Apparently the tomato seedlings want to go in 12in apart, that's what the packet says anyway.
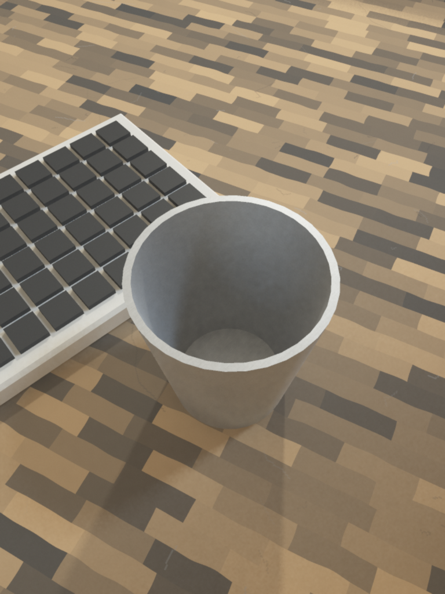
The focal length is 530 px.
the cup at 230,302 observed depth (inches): 10
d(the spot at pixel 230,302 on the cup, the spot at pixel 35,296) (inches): 4
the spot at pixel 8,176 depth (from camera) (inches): 12
